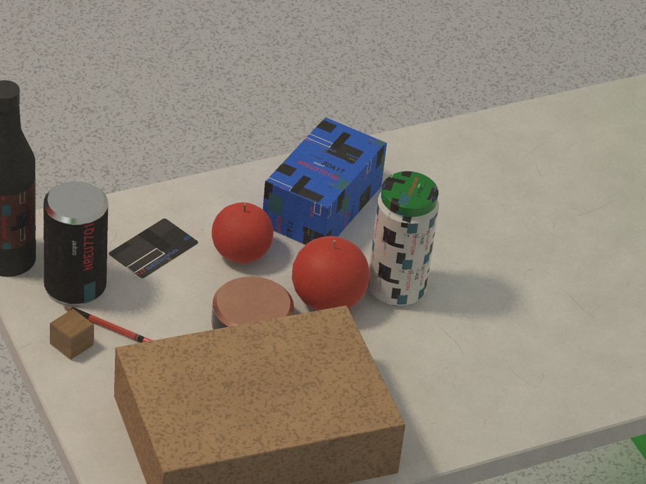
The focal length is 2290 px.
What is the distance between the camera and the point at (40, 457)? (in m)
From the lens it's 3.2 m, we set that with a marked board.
The camera is 3.2 m from the point at (40, 457).
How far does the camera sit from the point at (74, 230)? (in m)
It's 2.35 m away.
